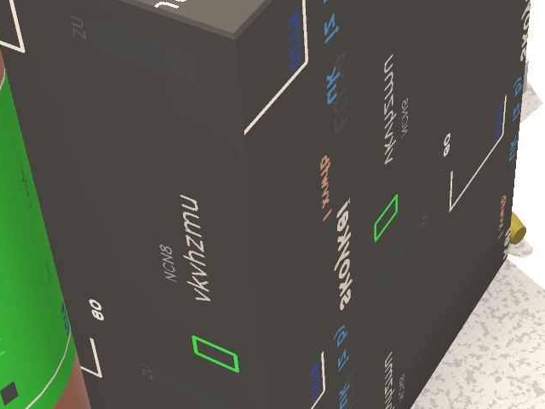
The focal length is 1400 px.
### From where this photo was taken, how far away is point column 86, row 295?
36.7 cm

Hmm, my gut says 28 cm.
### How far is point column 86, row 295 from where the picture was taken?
36.7 cm

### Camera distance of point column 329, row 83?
31.6 cm

